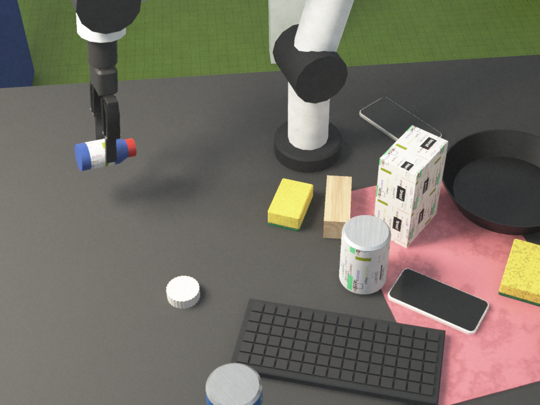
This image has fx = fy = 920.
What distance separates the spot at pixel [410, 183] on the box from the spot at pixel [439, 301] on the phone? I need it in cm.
Roughly 19 cm
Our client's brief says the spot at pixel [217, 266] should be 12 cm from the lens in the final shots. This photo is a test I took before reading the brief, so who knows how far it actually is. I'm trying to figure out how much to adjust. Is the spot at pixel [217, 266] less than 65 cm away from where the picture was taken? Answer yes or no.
No
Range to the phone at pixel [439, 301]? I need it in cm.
Roughly 141 cm
